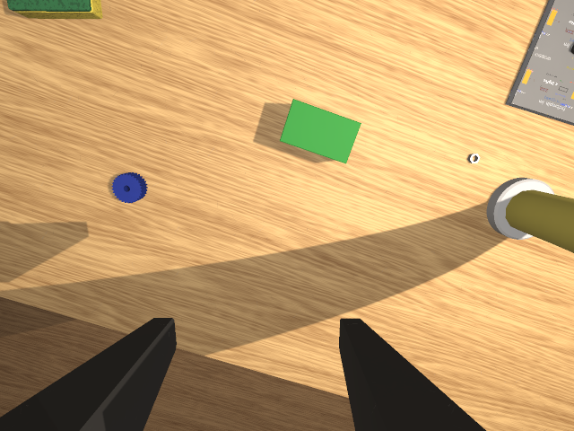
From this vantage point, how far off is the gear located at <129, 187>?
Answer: It's roughly 445 mm from the lens.
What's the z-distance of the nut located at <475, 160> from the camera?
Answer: About 457 mm.
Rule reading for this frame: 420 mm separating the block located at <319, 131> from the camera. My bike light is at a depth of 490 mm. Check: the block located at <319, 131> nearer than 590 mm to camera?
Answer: Yes.
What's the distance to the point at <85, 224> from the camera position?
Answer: 520 mm.
